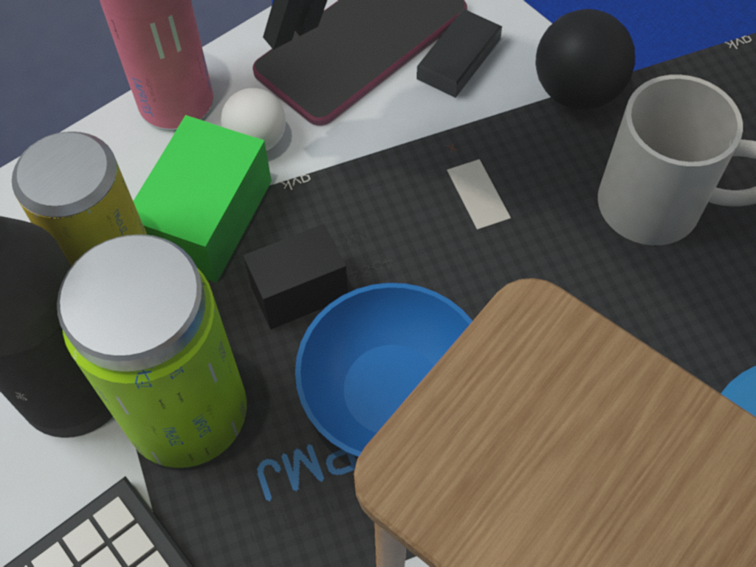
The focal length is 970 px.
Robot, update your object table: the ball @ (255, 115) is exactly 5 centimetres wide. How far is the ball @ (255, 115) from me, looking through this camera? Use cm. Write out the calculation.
Physical size: about 5.0 cm (as stated)
Endpoints: (228, 100), (284, 129)
Apparent size = sqrt((284 - 228)^2 + (129 - 100)^2) = 63 px
Depth = focal length * physical size / apparent size = 970 * 5.0 / 63 = 77.0 cm
